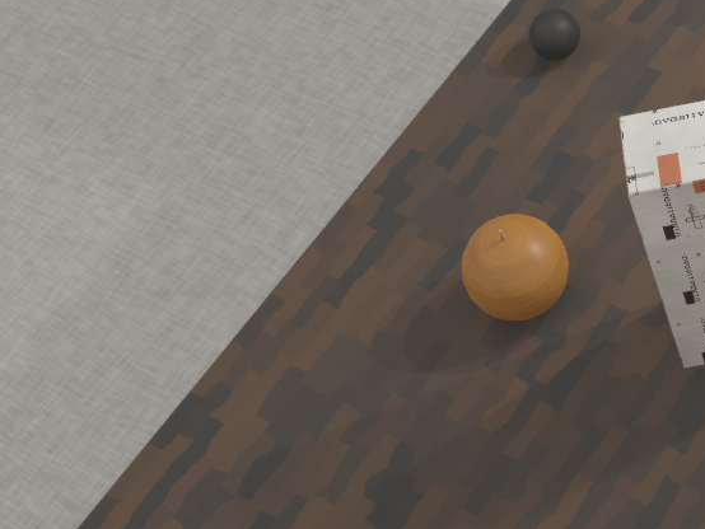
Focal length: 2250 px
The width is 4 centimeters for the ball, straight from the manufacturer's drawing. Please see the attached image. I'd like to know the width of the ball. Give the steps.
Real size ≈ 4.0 cm, as given
There's nothing to calculate: the width is 4.0 cm.
